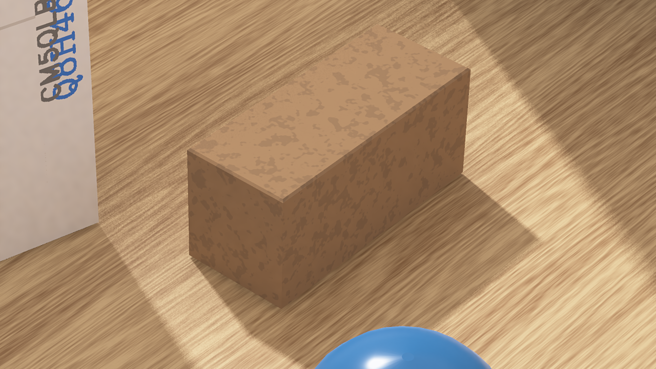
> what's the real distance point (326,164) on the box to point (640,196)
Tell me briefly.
The segment joining point (326,164) on the box and point (640,196) has a length of 0.13m.
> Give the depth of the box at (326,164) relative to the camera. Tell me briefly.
The box at (326,164) is at a depth of 0.724m.
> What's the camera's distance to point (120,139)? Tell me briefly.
The camera is separated from point (120,139) by 0.81m.
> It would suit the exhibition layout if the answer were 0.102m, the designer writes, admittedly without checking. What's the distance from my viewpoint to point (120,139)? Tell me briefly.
In camera coordinates, point (120,139) has a depth of 0.81m.
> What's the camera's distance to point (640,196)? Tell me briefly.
Along the camera's viewing axis, point (640,196) is 0.79m out.
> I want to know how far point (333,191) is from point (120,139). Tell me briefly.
The Euclidean distance from point (333,191) to point (120,139) measures 0.112m.
